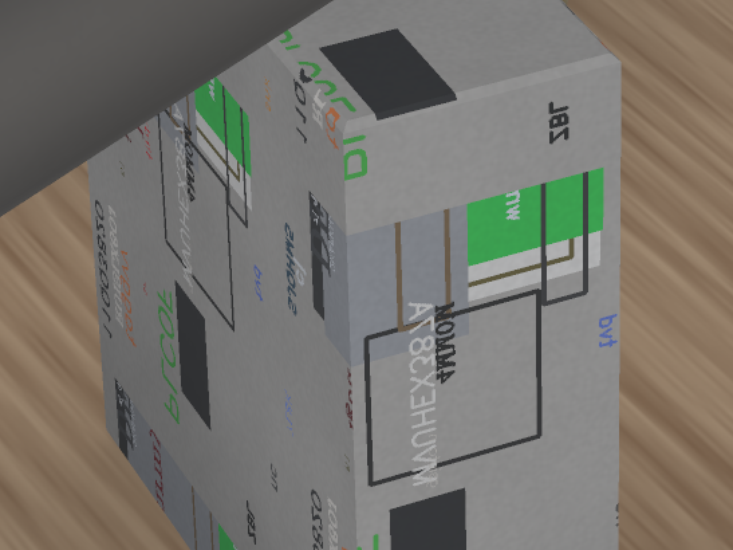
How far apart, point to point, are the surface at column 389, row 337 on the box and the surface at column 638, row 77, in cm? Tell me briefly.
Close to 15.7 centimetres.
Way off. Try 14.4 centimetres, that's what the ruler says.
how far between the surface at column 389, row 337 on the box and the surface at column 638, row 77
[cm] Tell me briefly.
It comes to 14.4 centimetres.
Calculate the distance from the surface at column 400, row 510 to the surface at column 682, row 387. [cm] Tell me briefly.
Straight line: 8 centimetres.
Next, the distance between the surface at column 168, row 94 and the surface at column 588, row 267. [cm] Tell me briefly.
Straight line: 9.7 centimetres.
